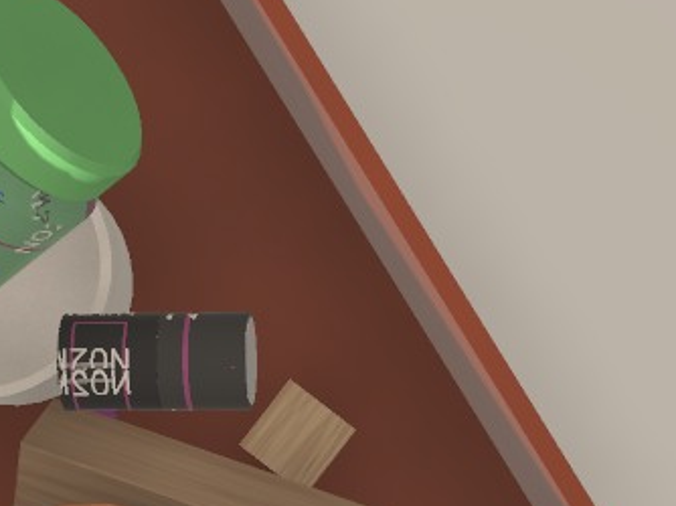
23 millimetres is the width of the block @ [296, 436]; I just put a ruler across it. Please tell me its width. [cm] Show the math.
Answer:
Actual span = 2.3 cm (from the question)
No estimate is needed, so the answer is 2.3 cm.
